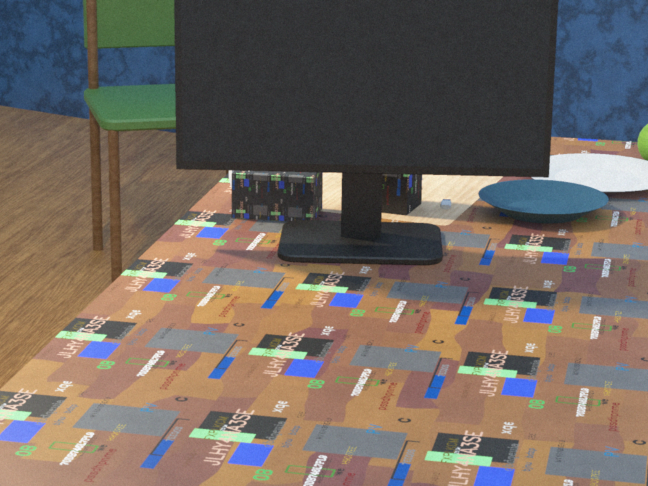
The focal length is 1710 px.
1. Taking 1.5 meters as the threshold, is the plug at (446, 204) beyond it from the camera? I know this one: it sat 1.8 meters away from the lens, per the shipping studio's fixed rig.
Yes.
